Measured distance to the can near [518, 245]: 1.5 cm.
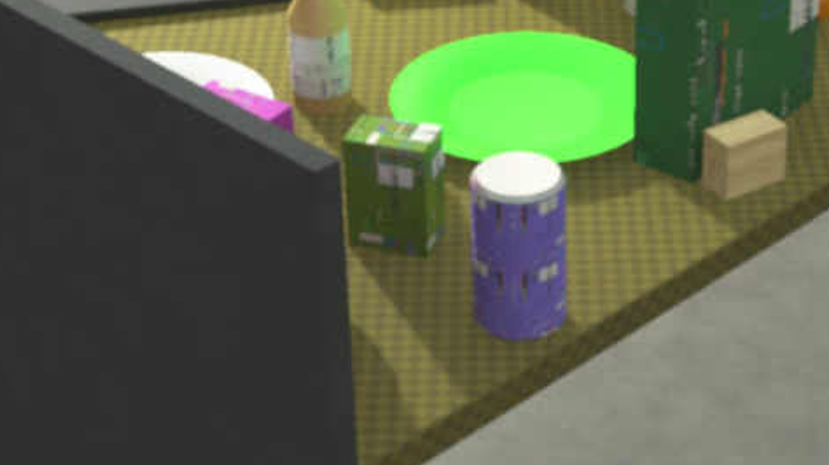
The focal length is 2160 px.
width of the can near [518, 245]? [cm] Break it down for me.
1.5 cm can't be right, so I'll go by the picture.
Depth ≈ 150.5 cm
Edges: (473, 247), (564, 247)
Size in pixels = 564 − 473 = 91 px
Real size = depth × size in pixels ÷ focal length = 150.5 × 91 ÷ 2160 = 6.3 cm
